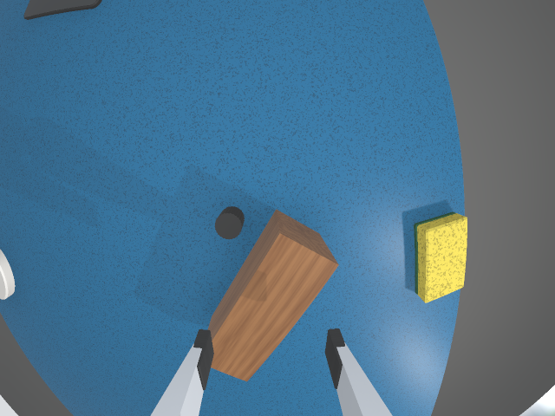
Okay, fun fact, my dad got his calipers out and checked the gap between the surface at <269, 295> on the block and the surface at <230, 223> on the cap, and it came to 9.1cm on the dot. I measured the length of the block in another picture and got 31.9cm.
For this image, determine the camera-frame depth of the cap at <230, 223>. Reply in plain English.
The depth is 28.3cm.
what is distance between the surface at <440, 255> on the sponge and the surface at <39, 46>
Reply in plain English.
Straight line: 70.3cm.
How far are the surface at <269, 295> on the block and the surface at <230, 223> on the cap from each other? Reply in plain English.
It comes to 9.1cm.
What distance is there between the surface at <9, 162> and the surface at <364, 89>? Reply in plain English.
58.2cm
